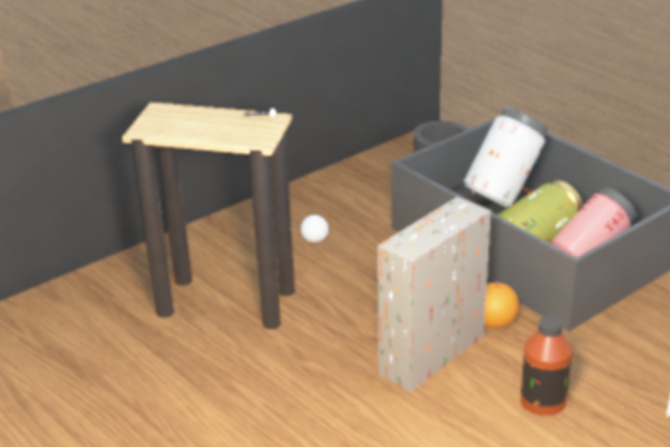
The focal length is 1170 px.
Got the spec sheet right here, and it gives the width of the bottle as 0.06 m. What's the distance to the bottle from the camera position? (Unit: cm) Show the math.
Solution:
Real size = 6.0 cm (as stated)
Endpoints: (522, 363), (568, 367)
Size in the image = √((568 - 522)² + (367 - 363)²) = 46 px
Distance from the camera = focal length · real size / size in the image = 1170 · 6.0 / 46 = 152.6 cm
